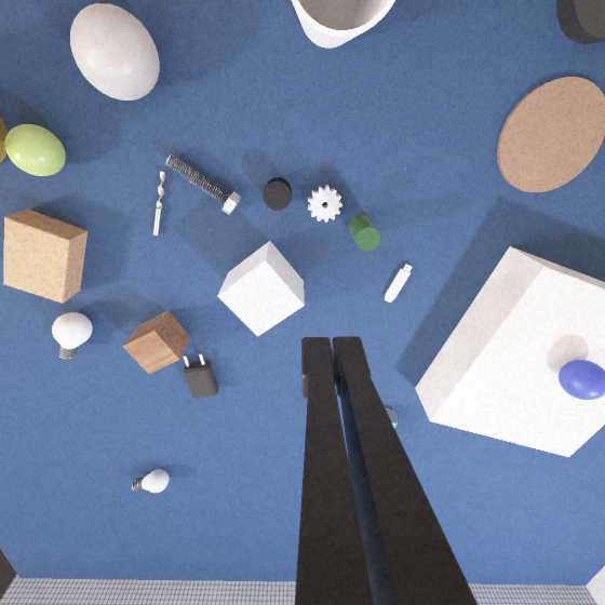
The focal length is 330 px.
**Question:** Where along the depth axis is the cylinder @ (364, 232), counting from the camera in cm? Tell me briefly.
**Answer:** The depth of the cylinder @ (364, 232) is 28.9 centimeters.

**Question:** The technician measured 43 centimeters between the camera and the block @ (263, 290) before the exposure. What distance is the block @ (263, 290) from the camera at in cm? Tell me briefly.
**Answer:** The camera is separated from the block @ (263, 290) by 43 centimeters.

